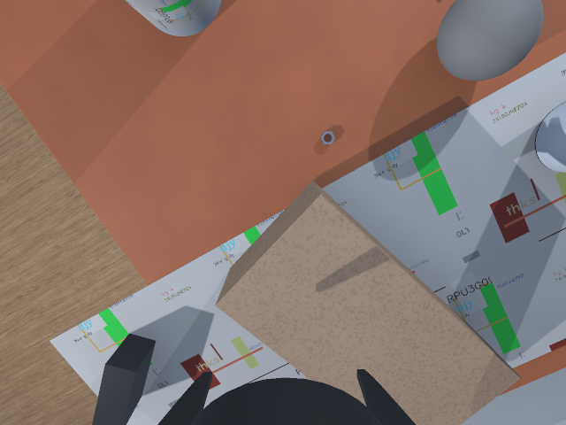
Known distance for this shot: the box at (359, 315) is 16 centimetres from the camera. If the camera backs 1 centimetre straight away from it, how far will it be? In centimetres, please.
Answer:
17 centimetres
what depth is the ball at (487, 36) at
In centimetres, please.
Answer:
13.7 centimetres
